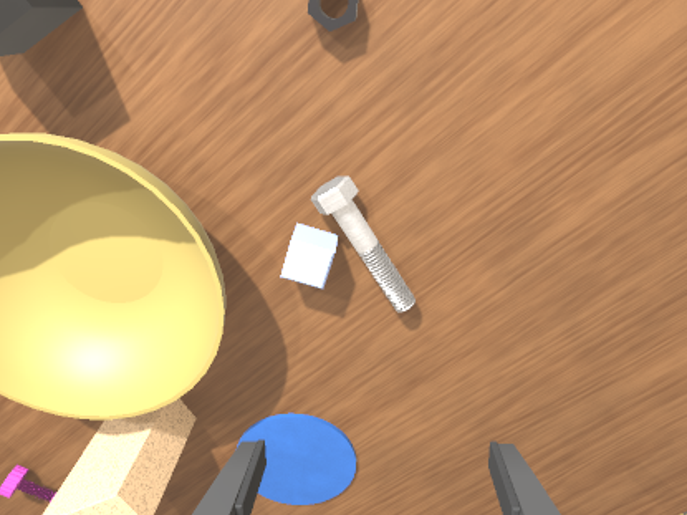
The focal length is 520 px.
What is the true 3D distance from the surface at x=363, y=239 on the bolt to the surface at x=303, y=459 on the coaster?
21.5 cm.

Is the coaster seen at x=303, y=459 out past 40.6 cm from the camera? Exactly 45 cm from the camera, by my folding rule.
Yes.

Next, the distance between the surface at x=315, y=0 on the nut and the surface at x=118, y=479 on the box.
32.5 cm.

